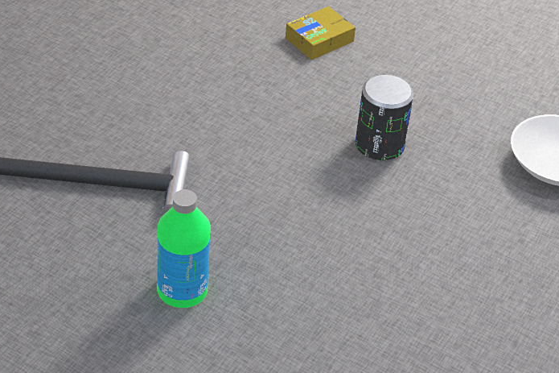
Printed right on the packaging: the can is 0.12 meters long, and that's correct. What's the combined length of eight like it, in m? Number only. 0.96
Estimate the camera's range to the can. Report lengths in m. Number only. 1.82
